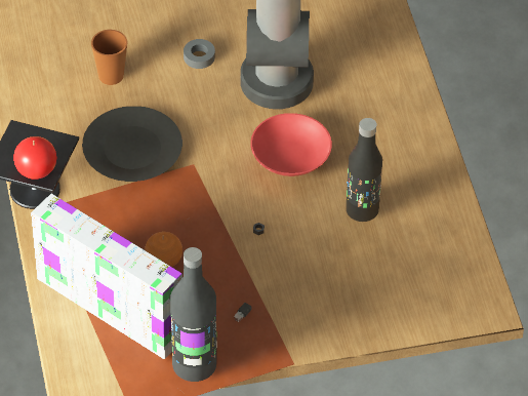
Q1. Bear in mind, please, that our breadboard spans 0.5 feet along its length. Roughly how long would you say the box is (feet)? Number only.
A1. 1

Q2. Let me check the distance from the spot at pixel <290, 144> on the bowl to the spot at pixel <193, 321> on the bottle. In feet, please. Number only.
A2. 1.9

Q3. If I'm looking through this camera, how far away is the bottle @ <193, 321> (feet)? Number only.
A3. 13

